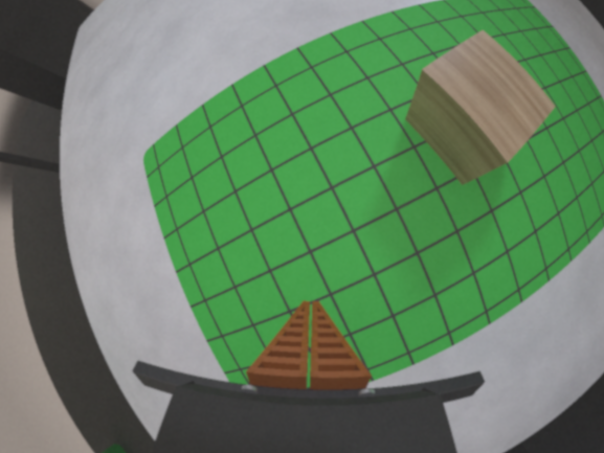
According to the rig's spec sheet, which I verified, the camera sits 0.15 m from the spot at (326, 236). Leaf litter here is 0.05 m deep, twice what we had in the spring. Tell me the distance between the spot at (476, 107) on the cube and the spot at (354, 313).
Straight line: 0.13 m.

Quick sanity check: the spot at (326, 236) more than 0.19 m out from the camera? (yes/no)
No.

